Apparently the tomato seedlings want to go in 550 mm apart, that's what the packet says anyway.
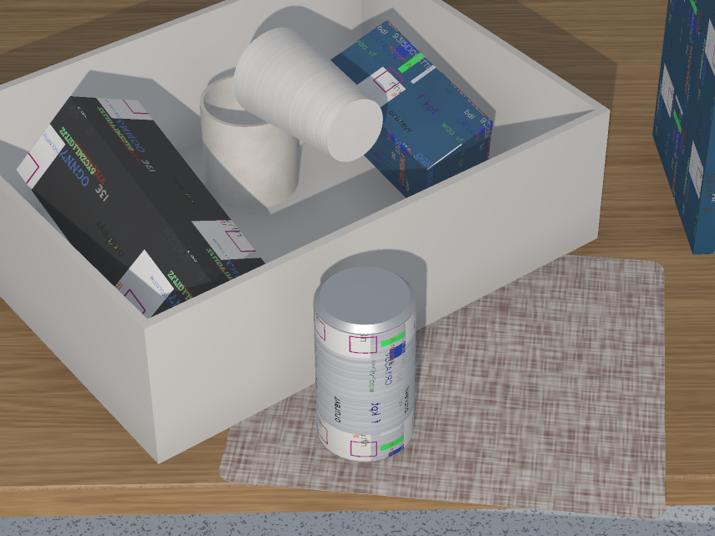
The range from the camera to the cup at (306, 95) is 1298 mm.
